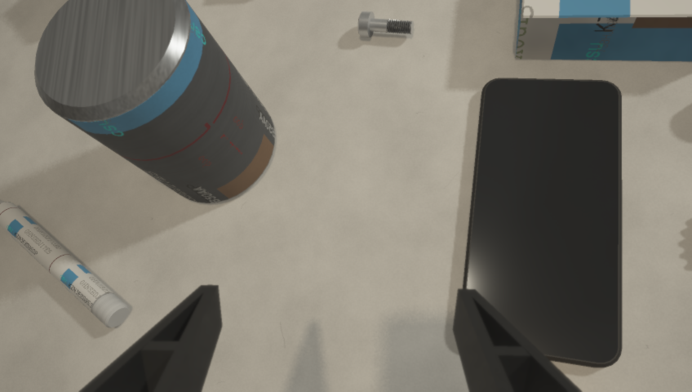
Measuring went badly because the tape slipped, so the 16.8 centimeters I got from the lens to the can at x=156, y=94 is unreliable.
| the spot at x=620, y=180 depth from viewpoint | 24.6 centimeters |
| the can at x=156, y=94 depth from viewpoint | 20.3 centimeters |
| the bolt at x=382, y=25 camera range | 30.5 centimeters |
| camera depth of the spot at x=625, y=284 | 23.7 centimeters |
